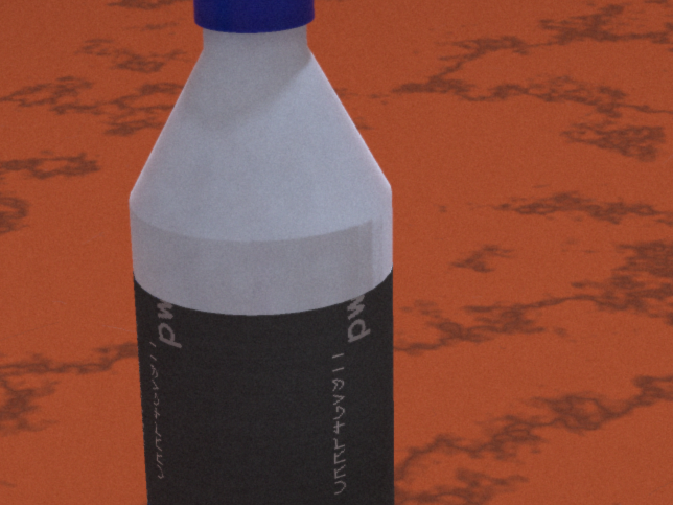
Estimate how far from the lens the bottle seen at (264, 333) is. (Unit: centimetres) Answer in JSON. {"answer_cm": 42.7}
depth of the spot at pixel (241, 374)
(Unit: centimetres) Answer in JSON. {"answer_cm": 43.1}
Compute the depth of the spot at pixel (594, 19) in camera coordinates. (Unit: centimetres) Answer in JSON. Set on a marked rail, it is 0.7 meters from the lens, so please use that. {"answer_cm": 70}
